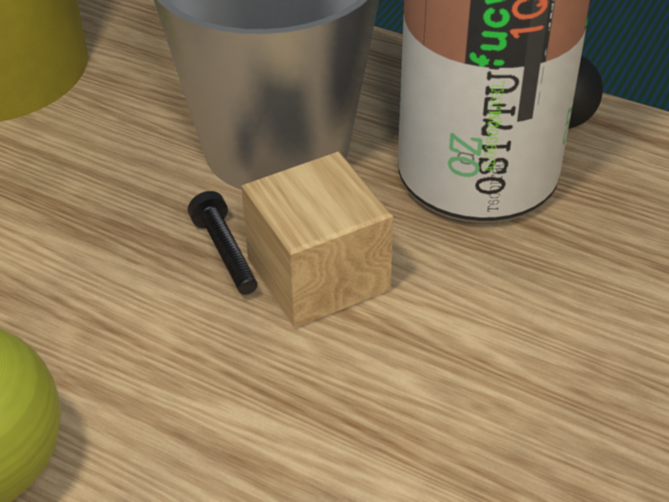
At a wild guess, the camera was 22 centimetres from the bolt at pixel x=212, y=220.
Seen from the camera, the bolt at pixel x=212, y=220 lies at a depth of 43.2 centimetres.
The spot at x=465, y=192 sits 42.9 centimetres from the camera.
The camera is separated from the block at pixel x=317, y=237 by 38.2 centimetres.
